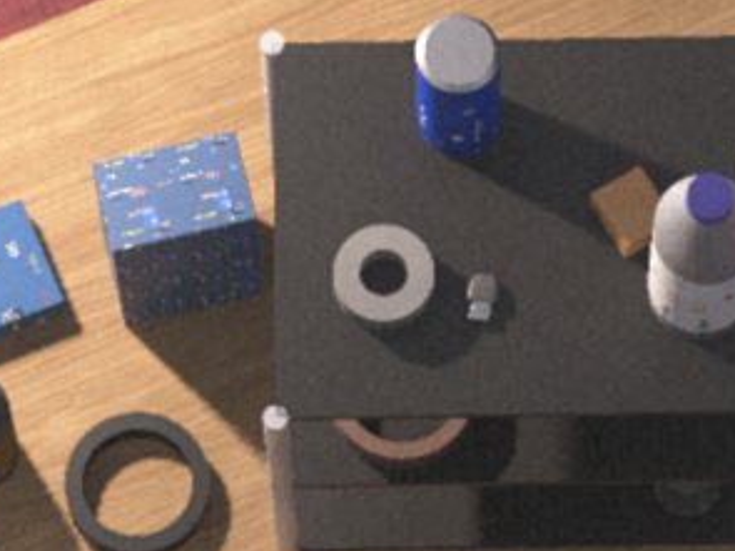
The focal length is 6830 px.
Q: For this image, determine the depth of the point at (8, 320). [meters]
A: 4.72
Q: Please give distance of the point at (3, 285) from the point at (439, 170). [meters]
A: 0.43
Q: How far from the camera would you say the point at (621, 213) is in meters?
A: 4.4
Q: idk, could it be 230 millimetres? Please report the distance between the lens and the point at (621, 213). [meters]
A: 4.4
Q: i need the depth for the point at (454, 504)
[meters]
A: 4.7
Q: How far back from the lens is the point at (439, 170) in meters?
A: 4.43
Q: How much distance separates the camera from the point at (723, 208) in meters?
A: 4.22
